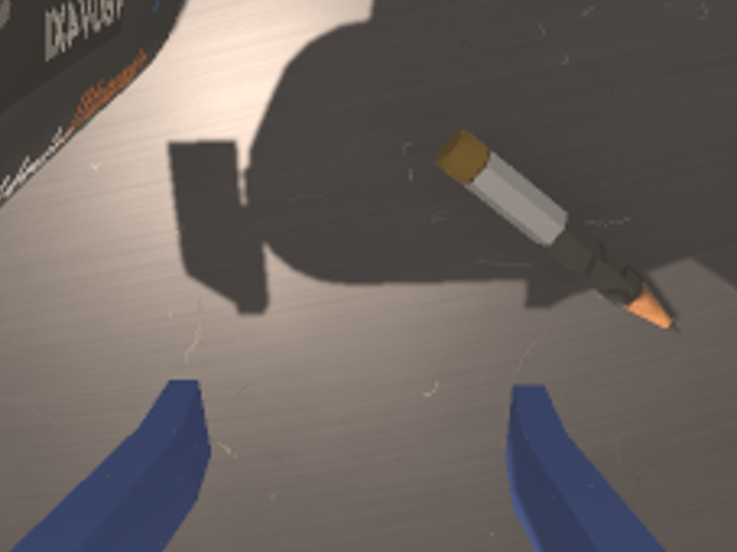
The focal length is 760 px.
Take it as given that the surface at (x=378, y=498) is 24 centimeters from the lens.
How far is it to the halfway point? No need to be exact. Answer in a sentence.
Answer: That comes to 12 centimeters.
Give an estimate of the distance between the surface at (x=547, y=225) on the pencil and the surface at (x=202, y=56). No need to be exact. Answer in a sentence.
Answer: The direct distance between the surface at (x=547, y=225) on the pencil and the surface at (x=202, y=56) works out to 9 centimeters.
